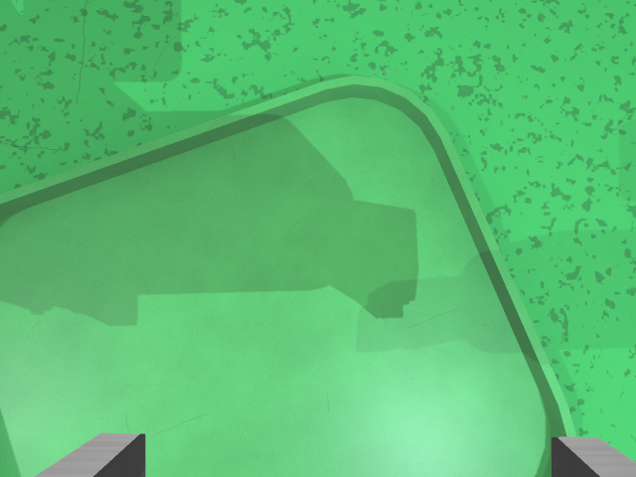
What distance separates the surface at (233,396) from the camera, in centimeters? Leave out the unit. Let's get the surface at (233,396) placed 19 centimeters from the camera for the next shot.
20.8
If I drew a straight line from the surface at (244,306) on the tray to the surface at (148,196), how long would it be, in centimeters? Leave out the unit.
7
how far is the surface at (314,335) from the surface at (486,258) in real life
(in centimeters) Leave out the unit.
8.9
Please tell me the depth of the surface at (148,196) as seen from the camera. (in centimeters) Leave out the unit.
22.1
